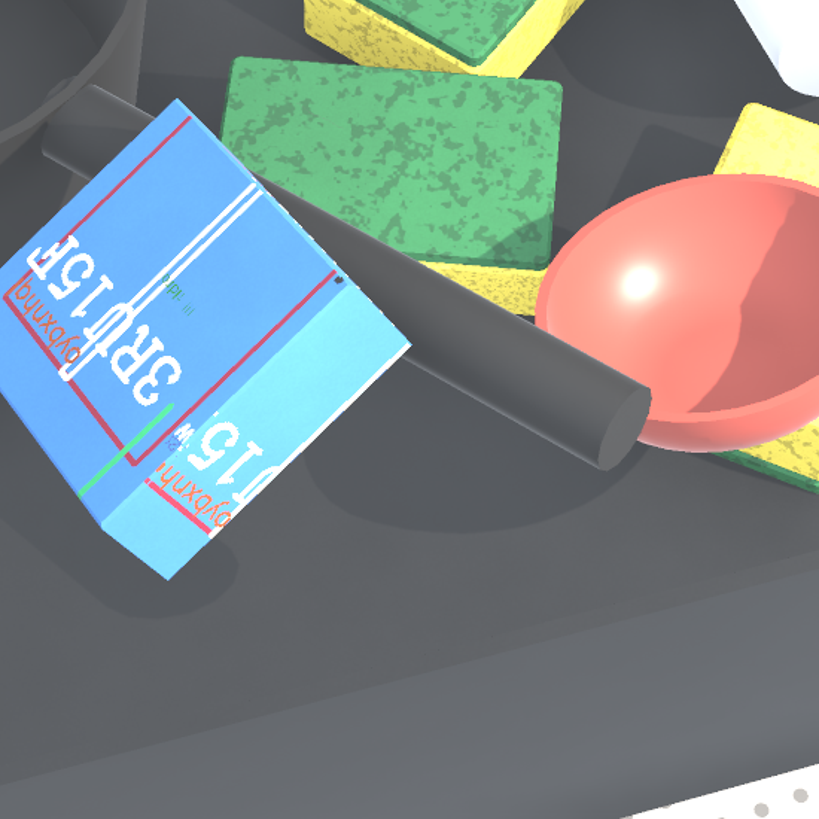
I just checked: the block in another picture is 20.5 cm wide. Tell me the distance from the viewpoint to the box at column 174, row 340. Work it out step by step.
Actual size ~ 7.7 cm
Endpoints: (49, 458), (294, 221)
Apparent size = sqrt((294 - 49)**2 + (458 - 221)**2) = 341 px
Focal length ~ 2880 px
Depth = focal length * actual size / apparent size = 2880 * 7.7 / 341 = 65.0 cm
